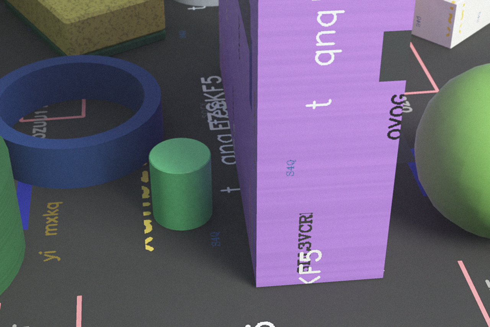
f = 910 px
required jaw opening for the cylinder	3 centimetres
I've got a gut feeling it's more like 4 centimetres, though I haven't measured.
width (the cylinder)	3 centimetres
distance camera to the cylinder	41 centimetres
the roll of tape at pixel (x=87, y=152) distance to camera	44 centimetres
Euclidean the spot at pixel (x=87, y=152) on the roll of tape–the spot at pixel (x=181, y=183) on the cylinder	6 centimetres
